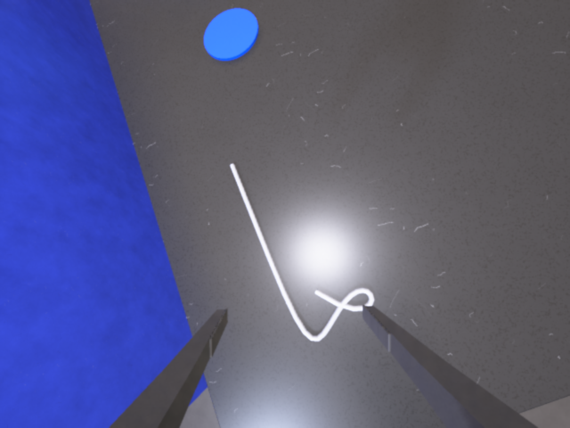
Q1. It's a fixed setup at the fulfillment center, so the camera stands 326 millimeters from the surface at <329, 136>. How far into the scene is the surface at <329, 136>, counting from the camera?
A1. The distance from the camera to the surface at <329, 136> is 326 millimeters.

